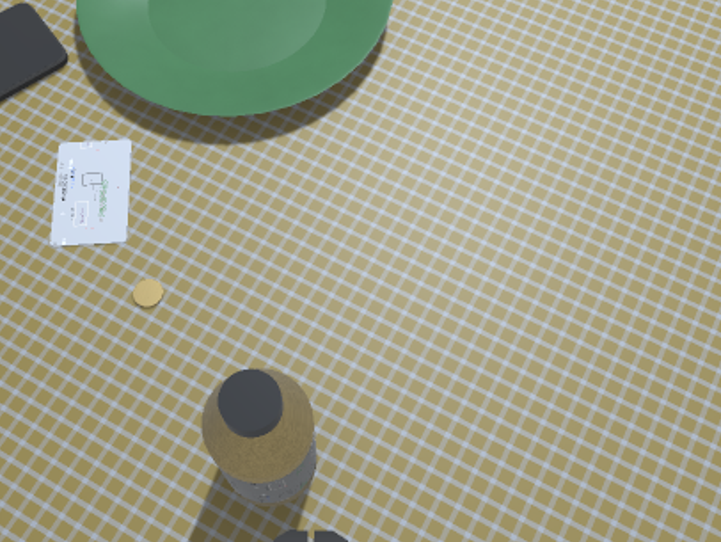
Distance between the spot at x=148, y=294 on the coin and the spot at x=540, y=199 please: Around 28.3 cm
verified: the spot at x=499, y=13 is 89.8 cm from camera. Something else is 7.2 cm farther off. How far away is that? 97 cm
